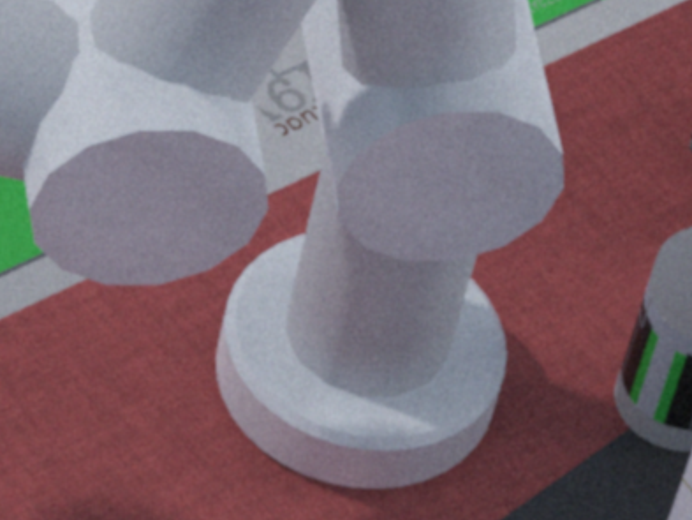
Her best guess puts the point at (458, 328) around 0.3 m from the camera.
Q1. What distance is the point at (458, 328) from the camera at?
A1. 2.29 m

